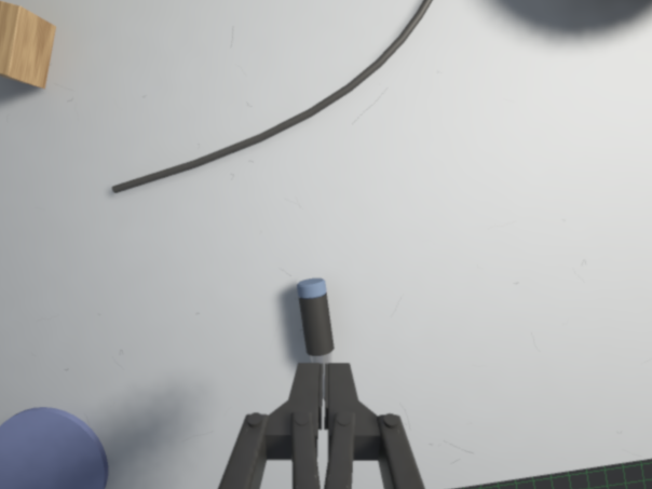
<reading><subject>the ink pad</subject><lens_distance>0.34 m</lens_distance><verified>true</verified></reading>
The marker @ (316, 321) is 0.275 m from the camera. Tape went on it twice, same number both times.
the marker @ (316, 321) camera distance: 0.275 m
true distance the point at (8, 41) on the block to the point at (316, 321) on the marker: 0.312 m
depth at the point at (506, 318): 0.288 m
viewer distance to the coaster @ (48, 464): 0.333 m
